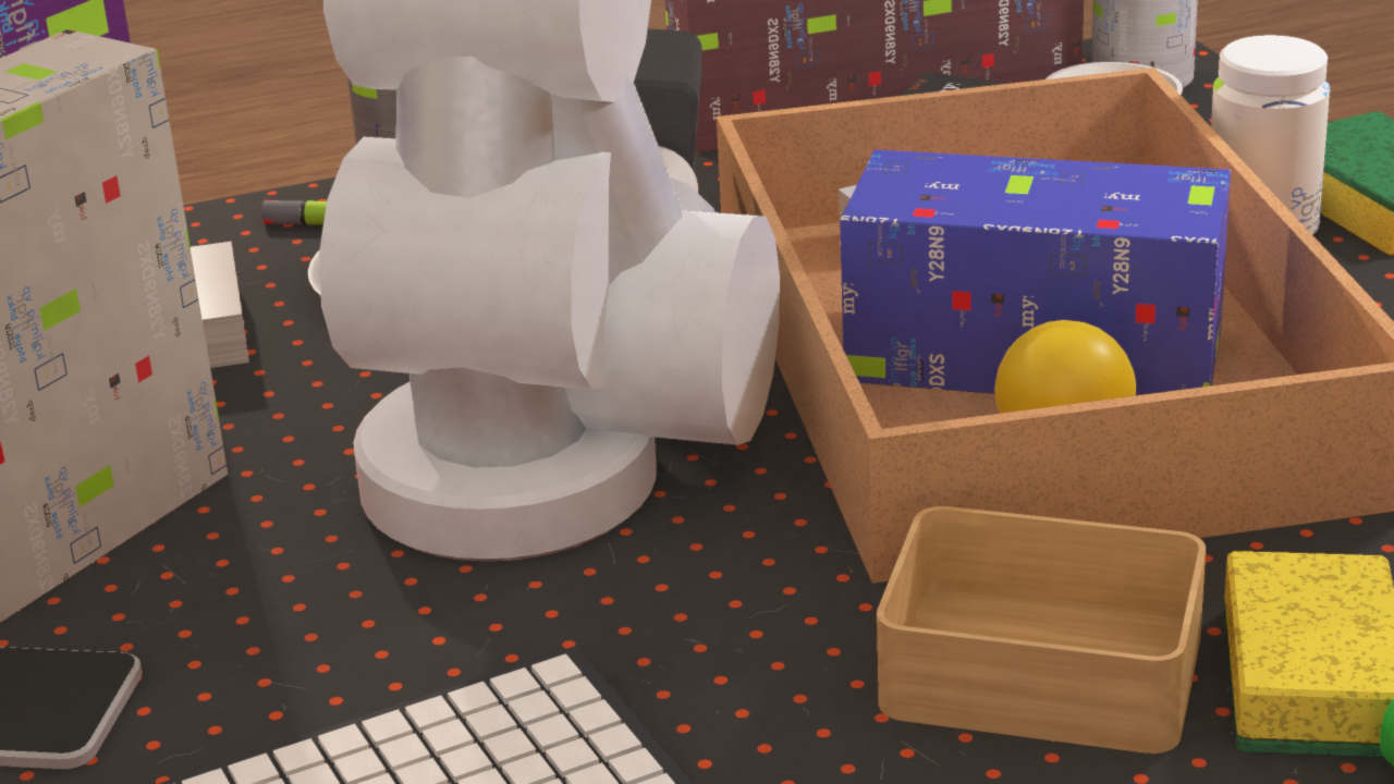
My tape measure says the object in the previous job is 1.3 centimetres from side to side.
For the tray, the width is 13 centimetres.
